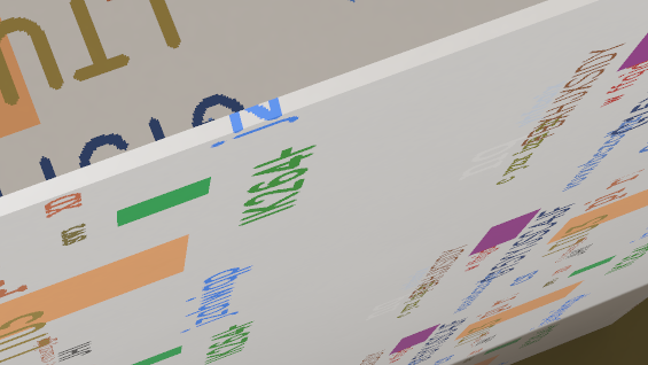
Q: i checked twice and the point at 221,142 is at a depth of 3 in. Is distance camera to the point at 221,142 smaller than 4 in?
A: Yes
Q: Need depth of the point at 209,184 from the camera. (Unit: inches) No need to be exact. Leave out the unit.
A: 3
